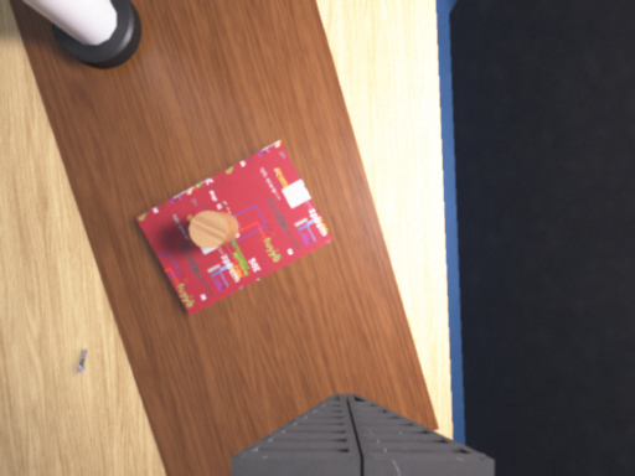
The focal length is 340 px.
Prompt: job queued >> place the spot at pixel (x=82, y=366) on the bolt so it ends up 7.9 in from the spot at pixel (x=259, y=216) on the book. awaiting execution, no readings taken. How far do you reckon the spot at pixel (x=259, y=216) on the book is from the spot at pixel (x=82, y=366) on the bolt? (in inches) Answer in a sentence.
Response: Measured point to point, the spot at pixel (x=259, y=216) on the book and the spot at pixel (x=82, y=366) on the bolt are 10.9 in apart.

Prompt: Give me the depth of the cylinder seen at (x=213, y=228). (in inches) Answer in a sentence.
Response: The camera is separated from the cylinder seen at (x=213, y=228) by 13.1 in.

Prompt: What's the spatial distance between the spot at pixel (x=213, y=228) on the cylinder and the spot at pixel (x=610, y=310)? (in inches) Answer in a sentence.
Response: A string stretched from the spot at pixel (x=213, y=228) on the cylinder to the spot at pixel (x=610, y=310) would measure 22.1 in.

